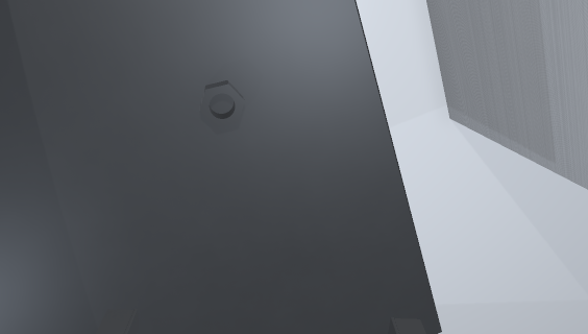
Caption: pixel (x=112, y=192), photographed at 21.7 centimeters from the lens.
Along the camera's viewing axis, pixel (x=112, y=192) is 21.7 centimeters out.
